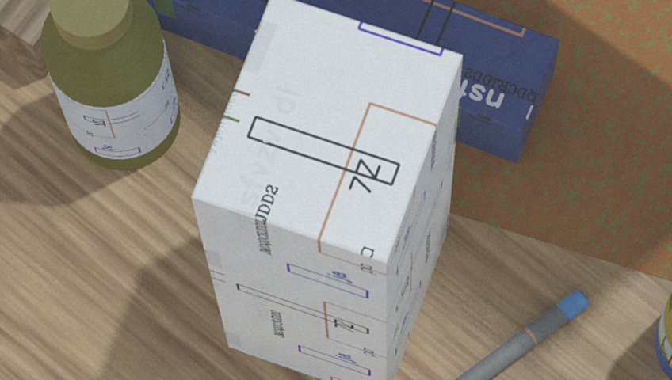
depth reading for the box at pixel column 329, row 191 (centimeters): 78.6
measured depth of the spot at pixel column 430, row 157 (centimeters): 81
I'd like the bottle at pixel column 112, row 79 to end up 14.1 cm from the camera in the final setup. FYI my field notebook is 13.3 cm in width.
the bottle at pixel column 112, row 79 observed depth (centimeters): 91.1
